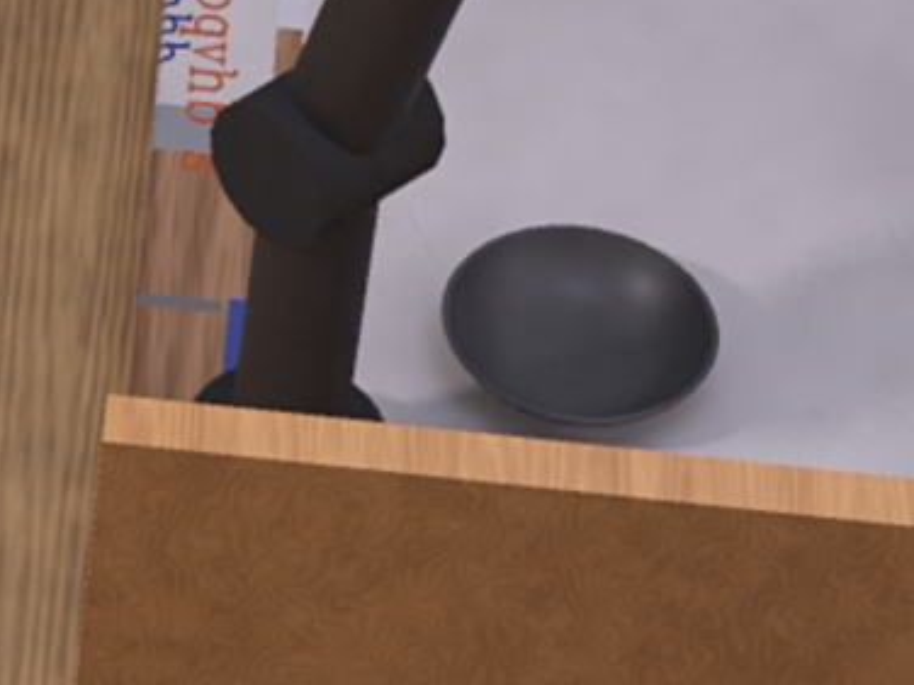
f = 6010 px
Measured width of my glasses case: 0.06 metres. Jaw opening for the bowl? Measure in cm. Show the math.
Depth ~ 246.9 cm
Endpoints: (443, 326), (718, 326)
Apparent span = 718 - 443 = 275 px
True span = depth * apparent span / focal length = 246.9 * 275 / 6010 = 11.3 cm
